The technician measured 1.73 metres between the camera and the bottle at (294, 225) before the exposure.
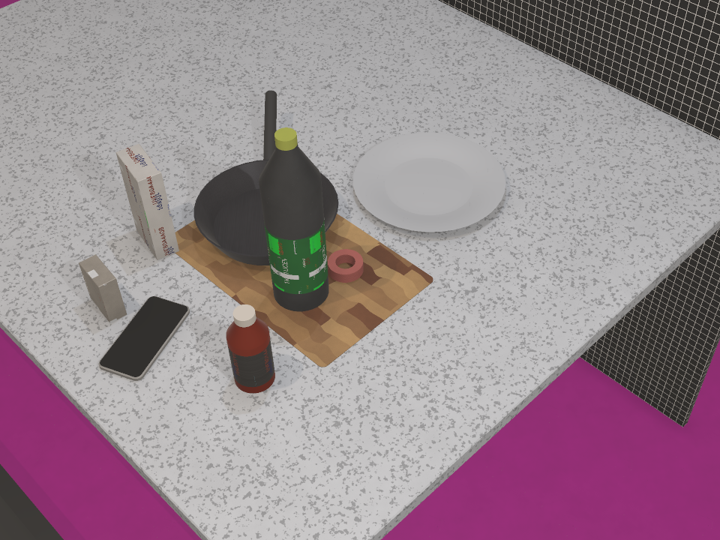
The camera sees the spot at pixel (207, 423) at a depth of 1.72 metres.
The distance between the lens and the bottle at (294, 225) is 1.73 metres.
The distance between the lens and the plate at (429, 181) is 2.16 metres.
